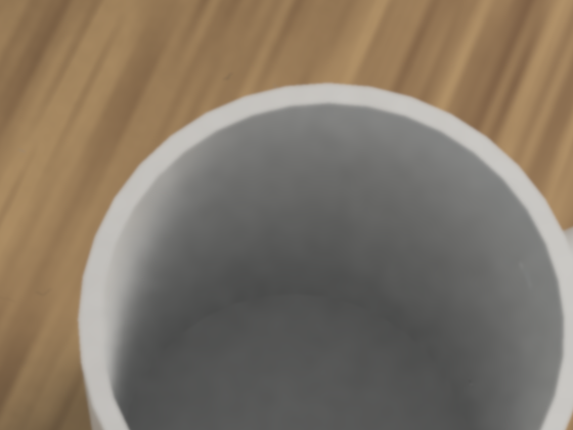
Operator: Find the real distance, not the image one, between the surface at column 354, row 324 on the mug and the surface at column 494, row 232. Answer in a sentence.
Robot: The distance is about 7.8 centimeters.
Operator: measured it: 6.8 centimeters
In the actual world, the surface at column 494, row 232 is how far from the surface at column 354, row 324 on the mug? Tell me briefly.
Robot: Straight line: 6.8 centimeters.
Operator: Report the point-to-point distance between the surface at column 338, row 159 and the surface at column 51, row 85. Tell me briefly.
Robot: Straight line: 8.7 centimeters.
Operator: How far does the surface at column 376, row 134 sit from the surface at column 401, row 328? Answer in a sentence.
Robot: It comes to 7.4 centimeters.
